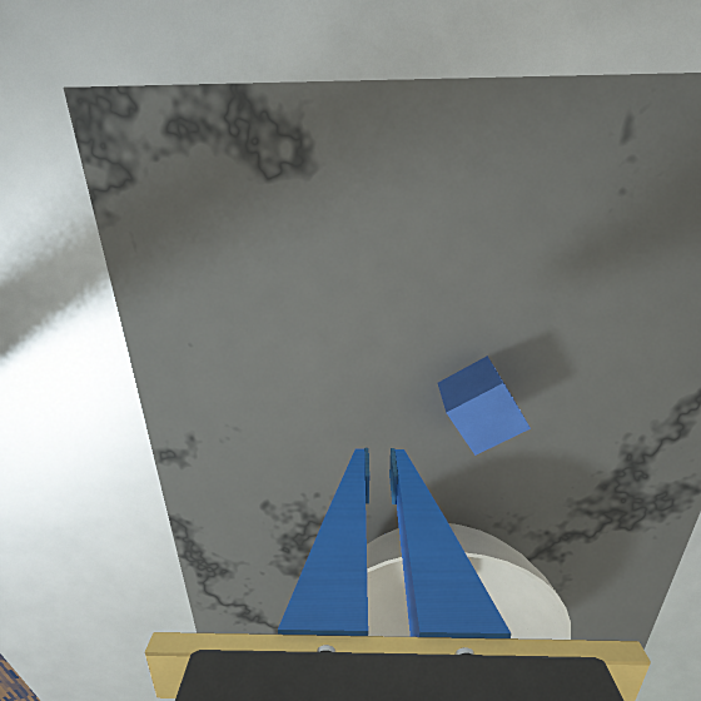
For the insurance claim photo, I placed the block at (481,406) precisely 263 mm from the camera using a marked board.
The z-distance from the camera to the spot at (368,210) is 255 mm.
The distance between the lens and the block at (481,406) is 263 mm.
